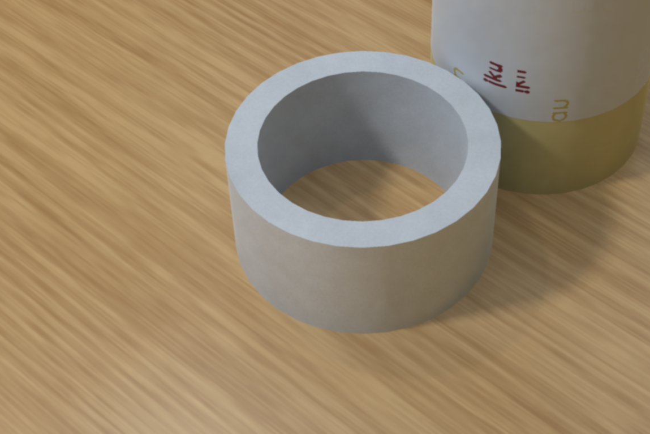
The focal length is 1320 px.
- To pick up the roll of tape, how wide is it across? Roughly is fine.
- about 9 centimeters
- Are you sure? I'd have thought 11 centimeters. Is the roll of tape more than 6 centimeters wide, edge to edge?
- yes
